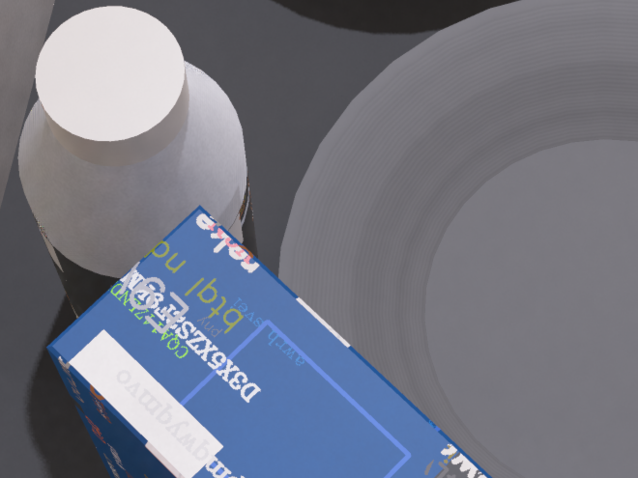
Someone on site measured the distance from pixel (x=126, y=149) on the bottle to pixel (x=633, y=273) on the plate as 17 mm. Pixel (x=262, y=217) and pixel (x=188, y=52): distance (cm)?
Straight line: 5.4 centimeters.
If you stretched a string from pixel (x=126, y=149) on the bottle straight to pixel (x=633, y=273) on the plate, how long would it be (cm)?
That 17 mm doesn't fit this picture. I'd estimate 17.4 centimeters.
